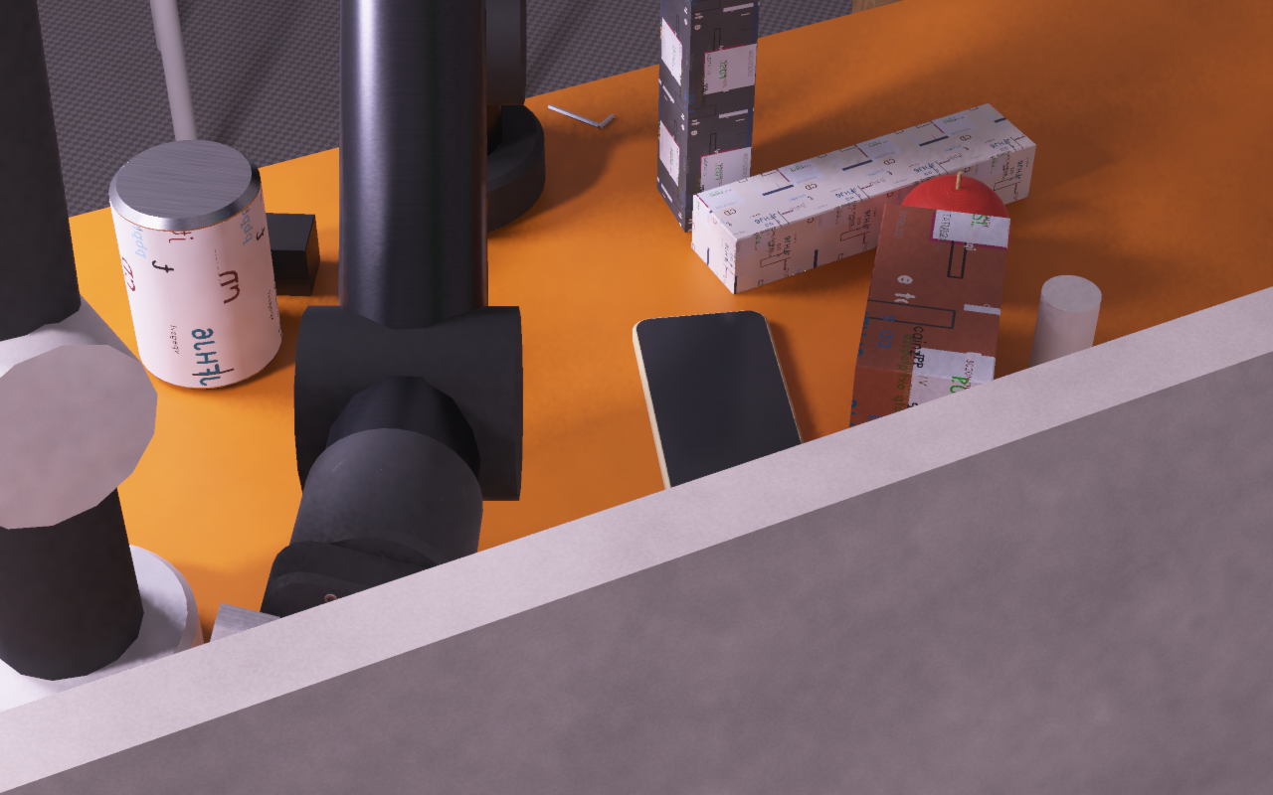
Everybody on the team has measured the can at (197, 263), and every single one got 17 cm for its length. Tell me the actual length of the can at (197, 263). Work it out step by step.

True size = 17.0 cm (your figure)
There's nothing to calculate: the length is 17.0 cm.
